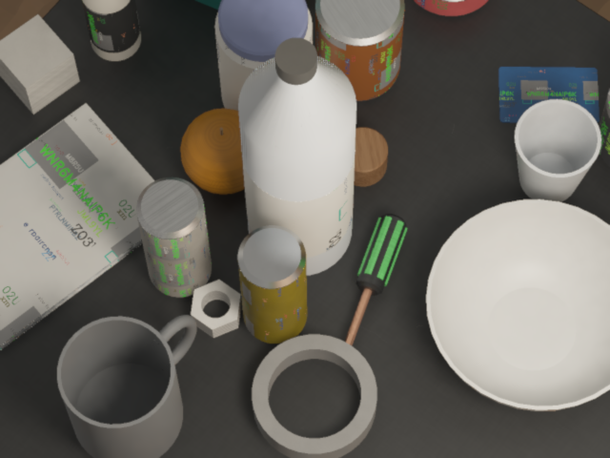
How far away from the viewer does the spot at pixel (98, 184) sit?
5.8 ft
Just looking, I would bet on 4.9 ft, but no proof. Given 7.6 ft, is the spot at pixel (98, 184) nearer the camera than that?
yes
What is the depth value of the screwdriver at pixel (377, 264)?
5.6 ft
